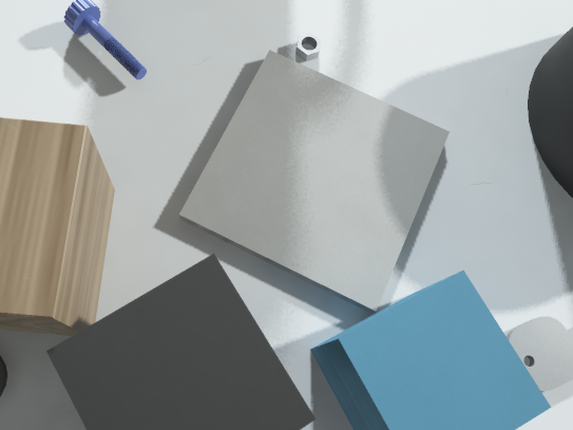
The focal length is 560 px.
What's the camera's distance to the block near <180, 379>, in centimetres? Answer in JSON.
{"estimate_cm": 14.6}
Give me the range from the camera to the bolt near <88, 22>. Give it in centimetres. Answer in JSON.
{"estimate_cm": 22.1}
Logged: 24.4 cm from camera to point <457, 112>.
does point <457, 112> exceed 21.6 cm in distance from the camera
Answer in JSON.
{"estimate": true}
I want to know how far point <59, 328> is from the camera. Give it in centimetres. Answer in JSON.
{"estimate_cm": 16.7}
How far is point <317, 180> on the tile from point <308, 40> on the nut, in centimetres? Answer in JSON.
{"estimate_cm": 6.5}
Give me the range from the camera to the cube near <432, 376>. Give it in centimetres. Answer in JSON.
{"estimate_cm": 16.5}
